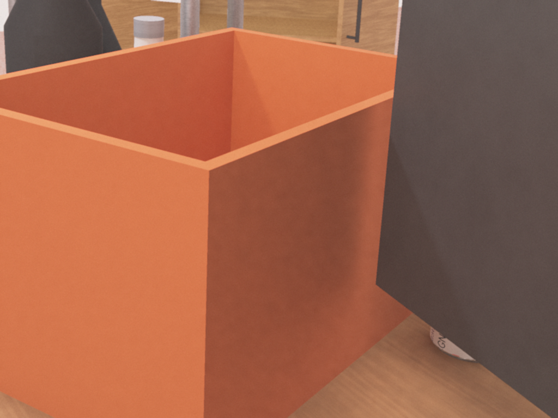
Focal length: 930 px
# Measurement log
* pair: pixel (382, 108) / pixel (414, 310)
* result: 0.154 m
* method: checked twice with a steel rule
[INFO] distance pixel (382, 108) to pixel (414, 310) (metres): 0.154
